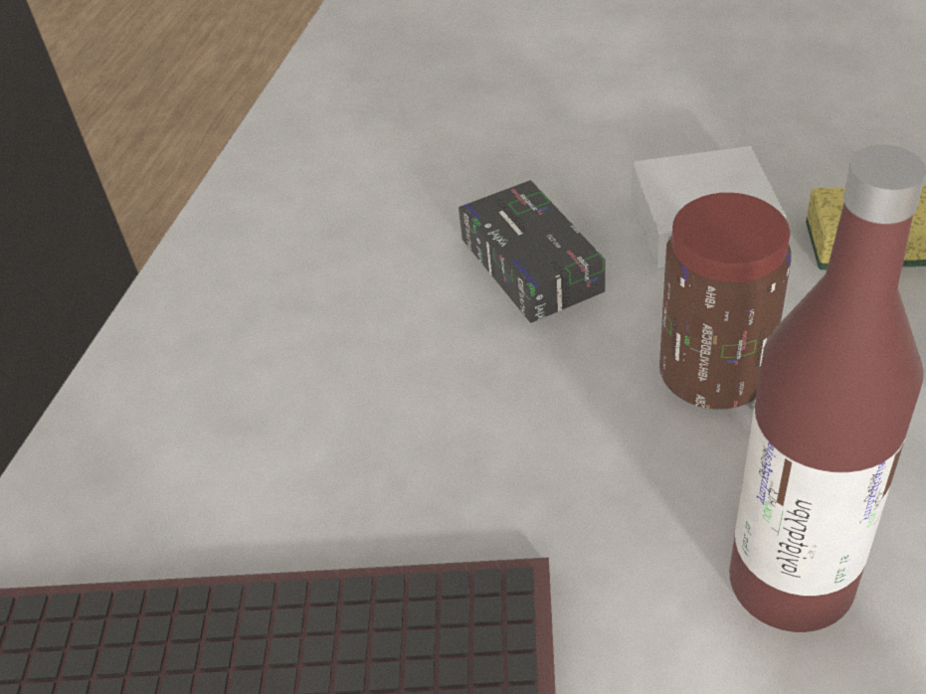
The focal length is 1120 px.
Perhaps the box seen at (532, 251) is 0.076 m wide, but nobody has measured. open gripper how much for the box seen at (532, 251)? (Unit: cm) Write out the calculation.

Distance from the camera: about 83.9 cm
Edges: (495, 278), (567, 219)
Size in the image = sqrt((567 - 495)^2 + (278 - 219)^2) = 93 px
Actual size = distance from the camera * size in the image / focal length = 83.9 * 93 / 1120 = 7.0 cm
